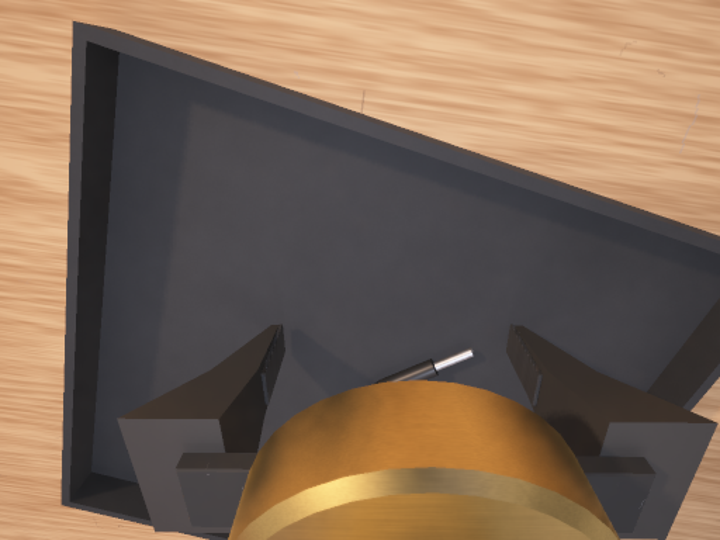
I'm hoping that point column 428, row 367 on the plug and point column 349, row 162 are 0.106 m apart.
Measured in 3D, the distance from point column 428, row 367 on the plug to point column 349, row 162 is 0.092 m.
